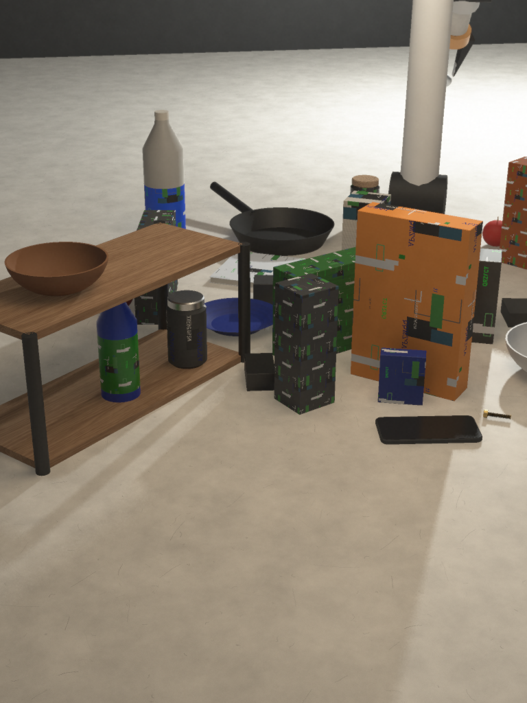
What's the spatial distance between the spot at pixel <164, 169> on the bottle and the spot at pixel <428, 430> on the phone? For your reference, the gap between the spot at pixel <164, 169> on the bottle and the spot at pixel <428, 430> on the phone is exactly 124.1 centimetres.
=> 124.1 centimetres
